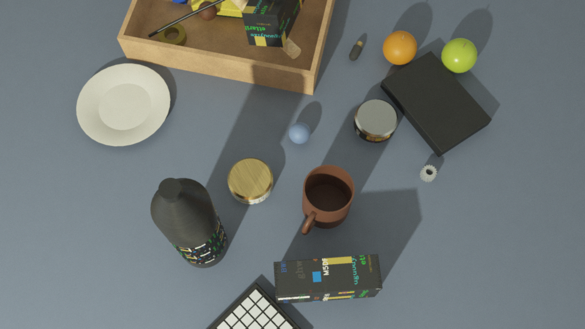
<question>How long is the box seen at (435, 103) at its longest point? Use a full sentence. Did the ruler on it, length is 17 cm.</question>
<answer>The span of the box seen at (435, 103) along its longest direction is 17 cm.</answer>
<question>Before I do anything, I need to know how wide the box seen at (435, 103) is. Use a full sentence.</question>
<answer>The span of the box seen at (435, 103) from edge to edge is 11.8 cm.</answer>
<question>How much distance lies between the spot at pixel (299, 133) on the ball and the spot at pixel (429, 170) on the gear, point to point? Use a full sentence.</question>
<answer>A straight line from the spot at pixel (299, 133) on the ball to the spot at pixel (429, 170) on the gear would be 22.9 cm long.</answer>
